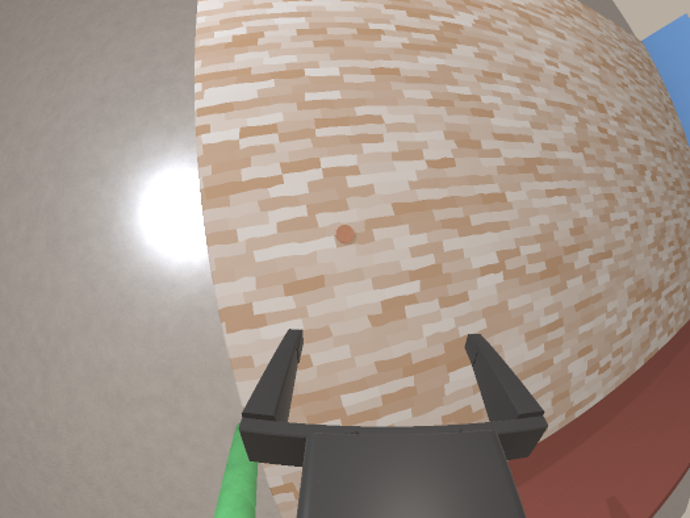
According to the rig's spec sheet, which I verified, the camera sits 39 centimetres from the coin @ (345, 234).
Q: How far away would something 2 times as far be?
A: 78 centimetres
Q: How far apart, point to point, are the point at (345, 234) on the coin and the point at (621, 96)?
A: 91 centimetres
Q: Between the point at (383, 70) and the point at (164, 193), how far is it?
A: 96.2 centimetres
